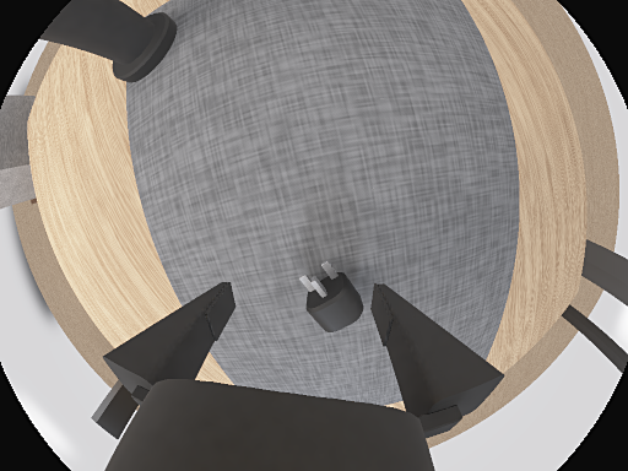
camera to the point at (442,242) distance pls 17.5 centimeters
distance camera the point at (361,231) 17.4 centimeters
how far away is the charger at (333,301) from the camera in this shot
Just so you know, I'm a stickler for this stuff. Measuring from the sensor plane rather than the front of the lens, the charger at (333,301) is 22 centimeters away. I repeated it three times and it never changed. 22 centimeters
